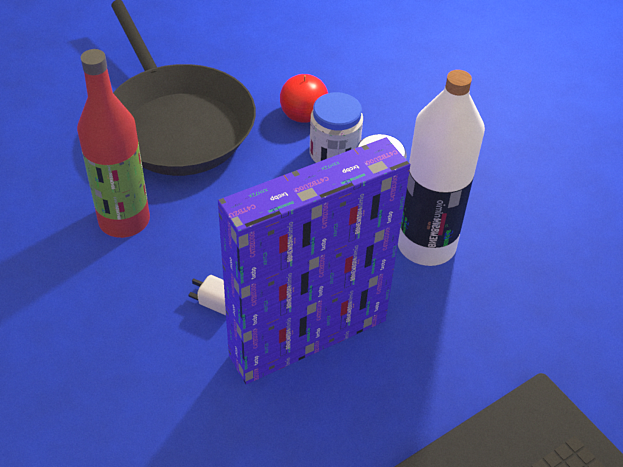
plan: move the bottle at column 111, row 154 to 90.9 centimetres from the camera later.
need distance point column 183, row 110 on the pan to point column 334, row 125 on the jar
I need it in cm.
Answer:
28.9 centimetres
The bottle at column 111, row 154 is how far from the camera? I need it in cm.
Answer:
119.7 centimetres
